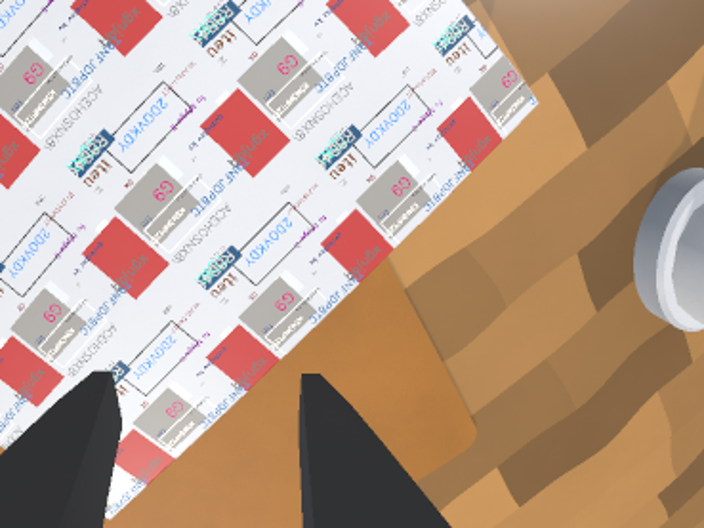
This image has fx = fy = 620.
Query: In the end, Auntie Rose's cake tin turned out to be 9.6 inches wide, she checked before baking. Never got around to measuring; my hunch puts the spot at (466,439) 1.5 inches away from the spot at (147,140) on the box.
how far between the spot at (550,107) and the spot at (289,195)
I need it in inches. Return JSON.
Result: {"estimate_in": 5.8}
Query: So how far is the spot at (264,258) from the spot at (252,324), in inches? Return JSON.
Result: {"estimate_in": 0.9}
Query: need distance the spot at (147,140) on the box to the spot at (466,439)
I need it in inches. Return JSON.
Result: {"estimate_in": 8.9}
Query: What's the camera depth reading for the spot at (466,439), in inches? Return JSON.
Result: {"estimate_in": 12.4}
